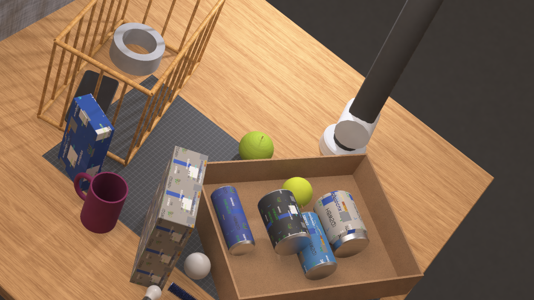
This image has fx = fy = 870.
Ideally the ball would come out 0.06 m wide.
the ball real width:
0.05 m
